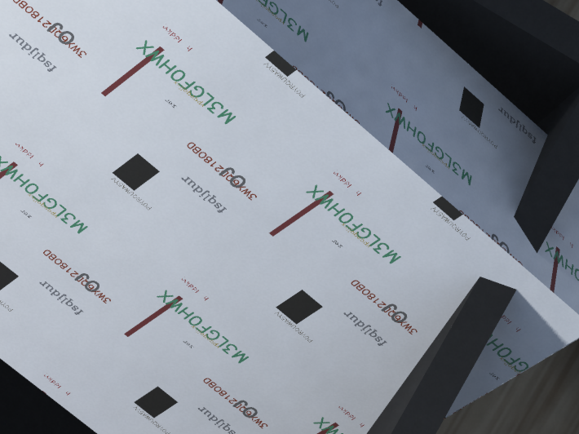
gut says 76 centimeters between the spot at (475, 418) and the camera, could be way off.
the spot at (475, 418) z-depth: 96 centimeters
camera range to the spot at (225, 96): 71 centimeters
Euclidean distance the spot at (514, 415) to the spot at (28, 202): 27 centimeters
